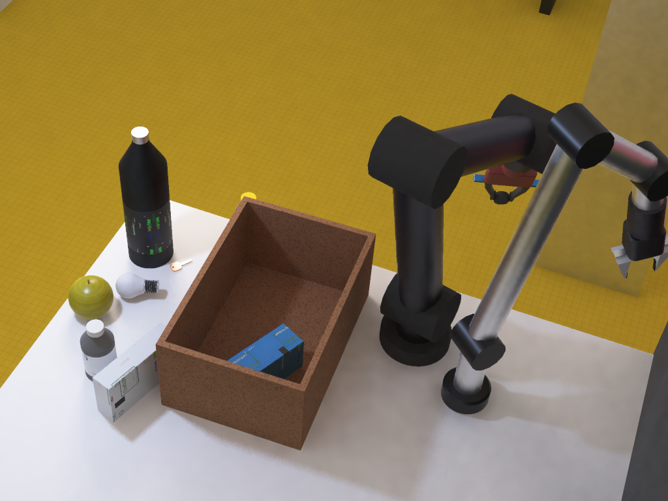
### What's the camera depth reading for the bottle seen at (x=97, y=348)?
Approximately 1.86 meters.

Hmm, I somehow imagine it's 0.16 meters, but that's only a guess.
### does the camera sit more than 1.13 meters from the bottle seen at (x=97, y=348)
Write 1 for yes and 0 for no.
1

